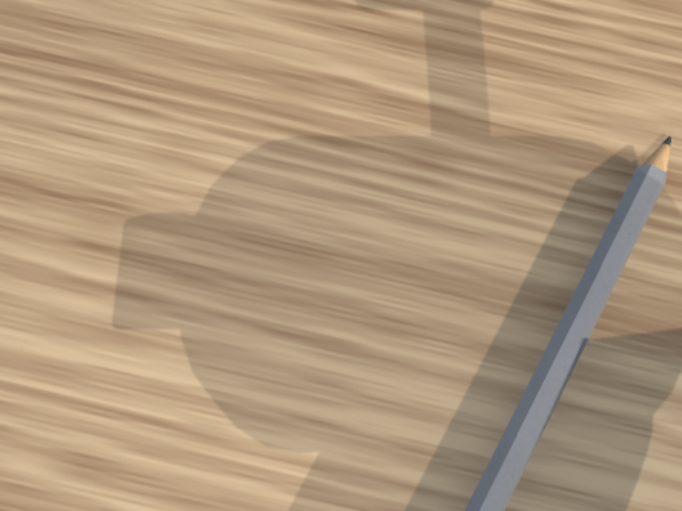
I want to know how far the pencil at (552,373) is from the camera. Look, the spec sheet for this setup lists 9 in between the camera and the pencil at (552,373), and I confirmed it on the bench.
9 in
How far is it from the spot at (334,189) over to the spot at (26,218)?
4.4 in
